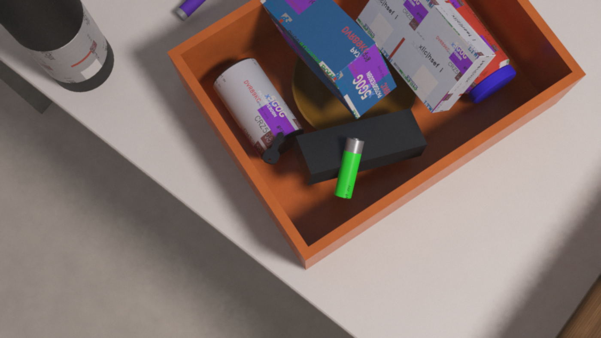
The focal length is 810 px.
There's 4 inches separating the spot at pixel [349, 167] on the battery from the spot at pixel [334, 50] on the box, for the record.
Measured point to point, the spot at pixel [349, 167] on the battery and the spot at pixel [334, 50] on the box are 4 inches apart.
